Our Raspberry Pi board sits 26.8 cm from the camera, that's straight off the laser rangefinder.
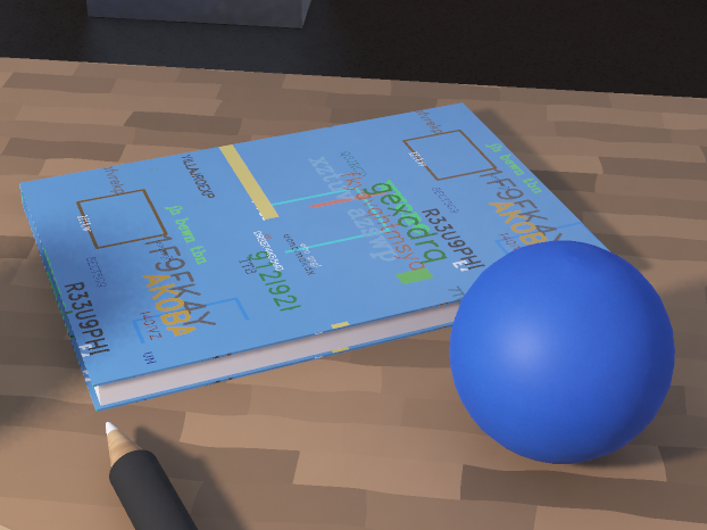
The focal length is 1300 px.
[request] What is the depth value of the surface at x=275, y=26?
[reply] approximately 289.6 cm
